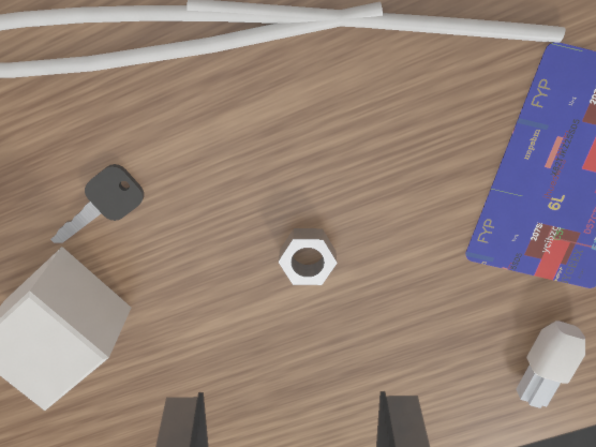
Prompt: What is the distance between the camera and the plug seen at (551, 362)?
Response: 273 millimeters

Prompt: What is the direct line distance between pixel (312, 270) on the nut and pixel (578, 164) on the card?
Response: 105 millimeters

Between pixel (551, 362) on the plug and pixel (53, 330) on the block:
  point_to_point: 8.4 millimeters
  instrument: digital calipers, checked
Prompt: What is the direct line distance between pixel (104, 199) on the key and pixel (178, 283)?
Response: 46 millimeters

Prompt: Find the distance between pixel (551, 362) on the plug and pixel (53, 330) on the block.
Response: That 8.4 millimeters doesn't fit this picture. I'd estimate 190 millimeters.

